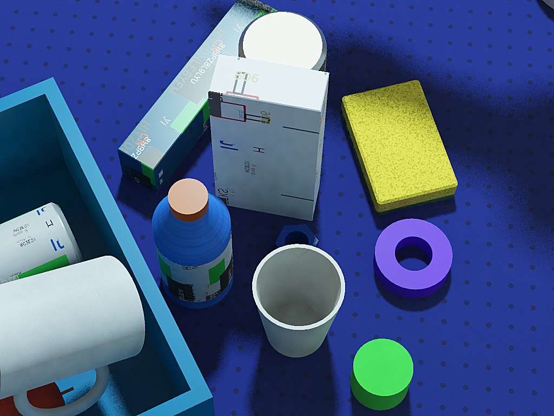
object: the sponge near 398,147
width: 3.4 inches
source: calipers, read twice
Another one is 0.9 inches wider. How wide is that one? 4.3 inches.
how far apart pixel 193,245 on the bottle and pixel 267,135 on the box ~4.7 inches.
